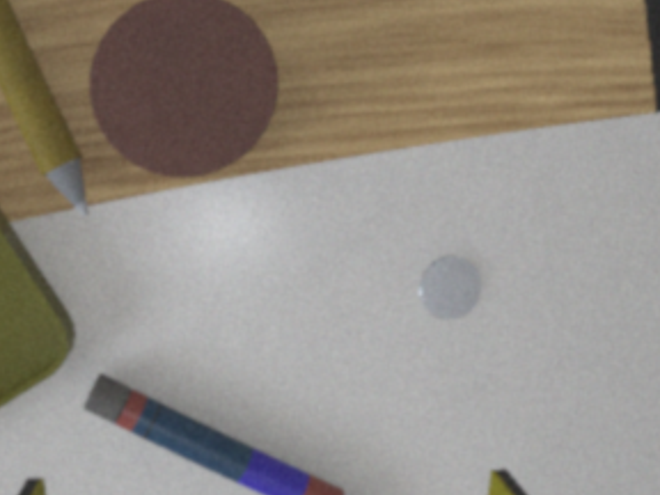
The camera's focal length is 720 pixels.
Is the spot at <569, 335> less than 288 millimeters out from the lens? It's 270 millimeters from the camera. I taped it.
Yes.
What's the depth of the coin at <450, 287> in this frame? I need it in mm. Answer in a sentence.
That's 257 millimeters.
